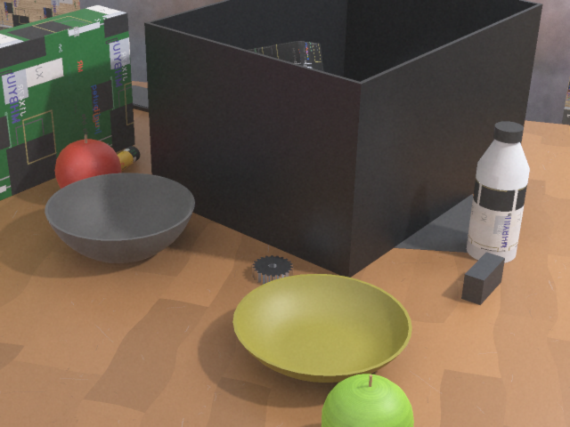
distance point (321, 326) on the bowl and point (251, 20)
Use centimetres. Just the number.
47
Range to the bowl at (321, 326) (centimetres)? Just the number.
90
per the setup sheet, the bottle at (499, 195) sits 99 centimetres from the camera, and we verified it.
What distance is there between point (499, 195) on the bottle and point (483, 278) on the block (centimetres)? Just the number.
10
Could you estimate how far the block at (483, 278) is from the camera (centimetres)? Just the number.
94
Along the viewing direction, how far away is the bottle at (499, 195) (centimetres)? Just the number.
99
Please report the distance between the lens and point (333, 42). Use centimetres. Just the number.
136
